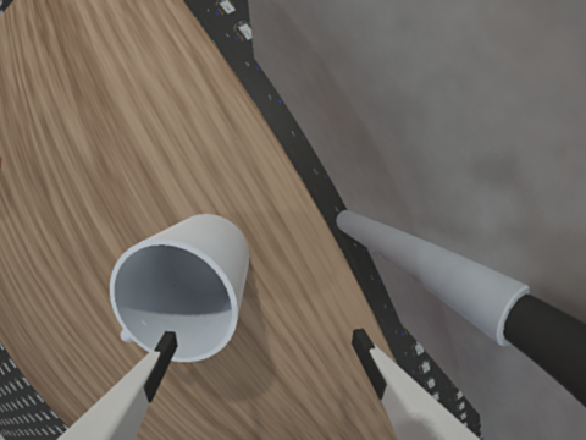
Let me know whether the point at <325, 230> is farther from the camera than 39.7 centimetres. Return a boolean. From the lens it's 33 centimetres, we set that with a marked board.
false
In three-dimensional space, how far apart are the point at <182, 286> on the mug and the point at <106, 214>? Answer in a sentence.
I get 14.2 centimetres.
